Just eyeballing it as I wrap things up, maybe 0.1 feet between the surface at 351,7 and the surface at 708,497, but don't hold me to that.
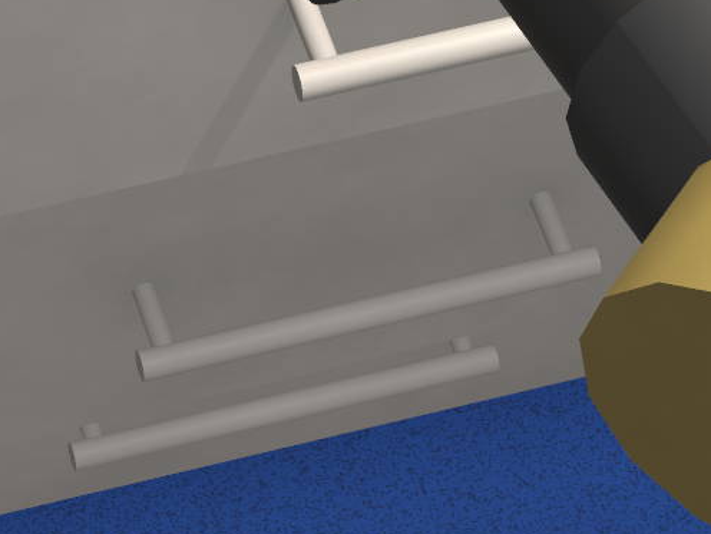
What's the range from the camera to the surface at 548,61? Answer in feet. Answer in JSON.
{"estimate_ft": 4.6}
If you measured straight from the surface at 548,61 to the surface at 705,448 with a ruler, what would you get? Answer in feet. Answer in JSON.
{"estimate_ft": 0.3}
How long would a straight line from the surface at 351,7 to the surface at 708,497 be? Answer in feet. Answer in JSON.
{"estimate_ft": 1.6}
